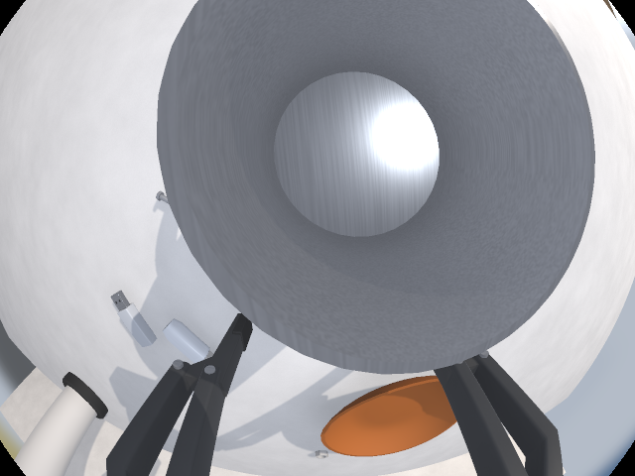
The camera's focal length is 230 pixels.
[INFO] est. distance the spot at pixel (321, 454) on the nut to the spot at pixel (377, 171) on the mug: 27.5 centimetres
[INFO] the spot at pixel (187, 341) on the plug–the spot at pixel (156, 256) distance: 5.5 centimetres
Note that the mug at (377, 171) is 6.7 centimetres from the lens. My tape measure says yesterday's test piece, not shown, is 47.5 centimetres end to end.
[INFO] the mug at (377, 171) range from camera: 6.7 centimetres
